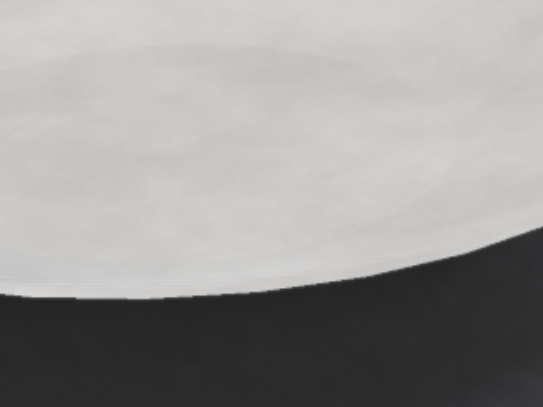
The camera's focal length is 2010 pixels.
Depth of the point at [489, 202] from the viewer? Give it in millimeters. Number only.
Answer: 474
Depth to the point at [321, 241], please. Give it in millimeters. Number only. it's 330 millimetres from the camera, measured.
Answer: 330
